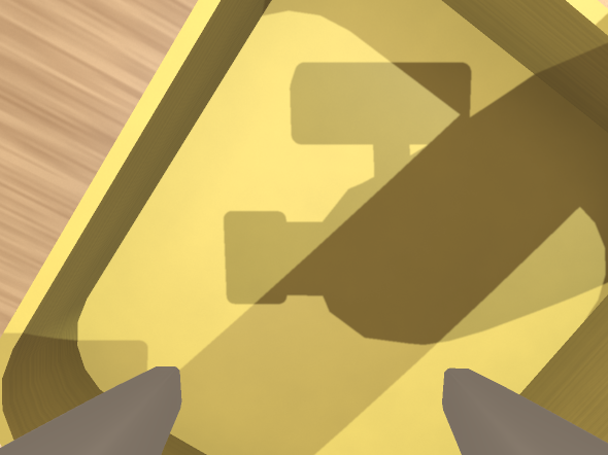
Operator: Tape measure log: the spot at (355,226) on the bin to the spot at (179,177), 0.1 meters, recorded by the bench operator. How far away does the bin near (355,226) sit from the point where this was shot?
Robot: The camera sees the bin near (355,226) at a depth of 0.22 meters.
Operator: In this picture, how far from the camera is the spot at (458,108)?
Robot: In camera coordinates, the spot at (458,108) has a depth of 0.21 meters.
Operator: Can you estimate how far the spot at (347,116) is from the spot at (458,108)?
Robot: The vector from the spot at (458,108) to the spot at (347,116) has a length of 0.06 meters.
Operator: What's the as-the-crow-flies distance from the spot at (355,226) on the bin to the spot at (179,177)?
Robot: The segment joining the spot at (355,226) on the bin and the spot at (179,177) has a length of 0.1 meters.
